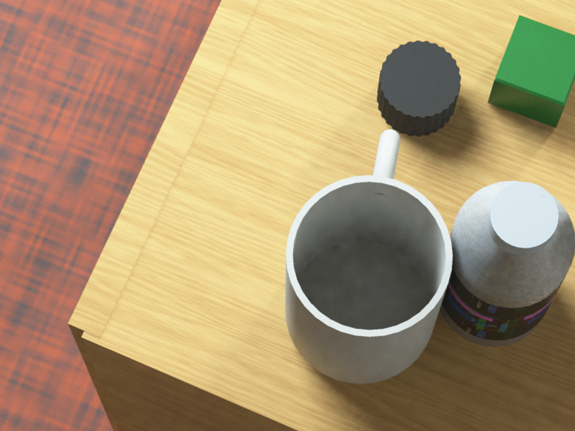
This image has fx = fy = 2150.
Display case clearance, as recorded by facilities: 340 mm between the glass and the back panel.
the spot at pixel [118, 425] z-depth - 1310 mm.
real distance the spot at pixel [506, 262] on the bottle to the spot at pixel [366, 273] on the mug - 132 mm.
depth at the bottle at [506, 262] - 958 mm.
